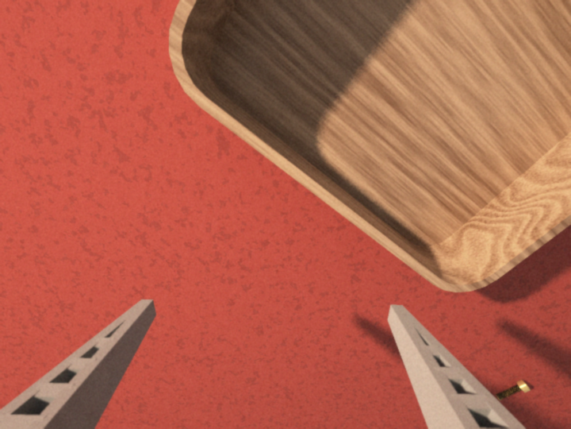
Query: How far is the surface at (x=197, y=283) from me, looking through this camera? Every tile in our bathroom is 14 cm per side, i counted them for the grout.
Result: 18 cm
